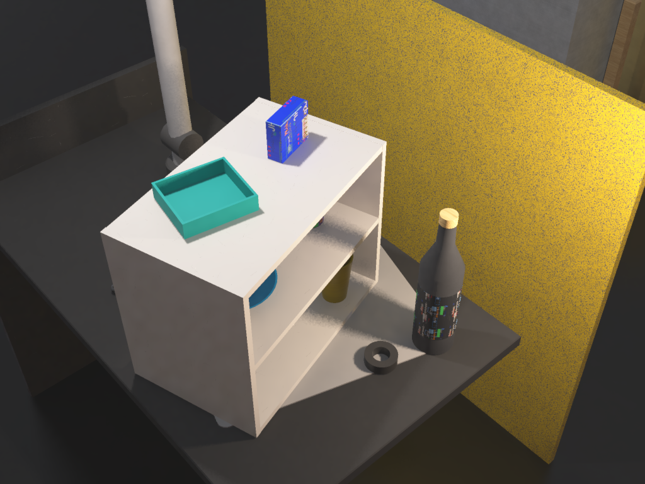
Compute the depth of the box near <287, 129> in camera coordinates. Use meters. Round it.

1.4

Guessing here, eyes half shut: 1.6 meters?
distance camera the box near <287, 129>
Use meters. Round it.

1.4

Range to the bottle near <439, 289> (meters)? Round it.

1.4

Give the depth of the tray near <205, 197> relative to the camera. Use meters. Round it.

1.3

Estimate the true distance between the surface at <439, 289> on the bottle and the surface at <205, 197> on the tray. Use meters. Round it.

0.4

